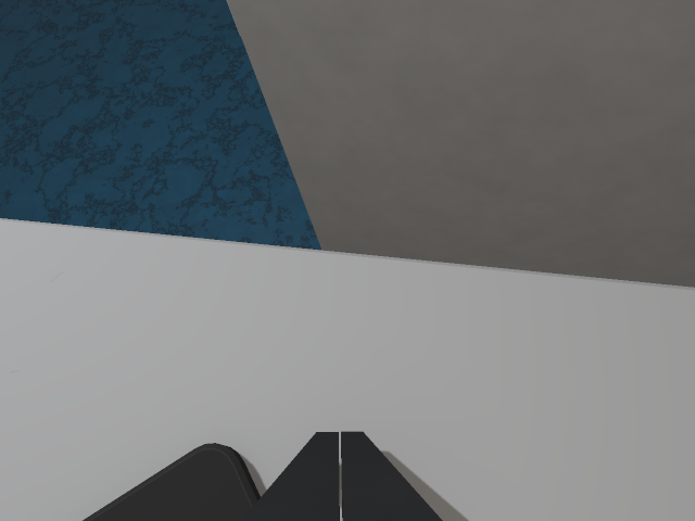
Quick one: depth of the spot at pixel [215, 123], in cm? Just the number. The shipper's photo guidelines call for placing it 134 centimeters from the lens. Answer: 128
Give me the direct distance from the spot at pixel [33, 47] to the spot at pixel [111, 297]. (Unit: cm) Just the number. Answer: 180
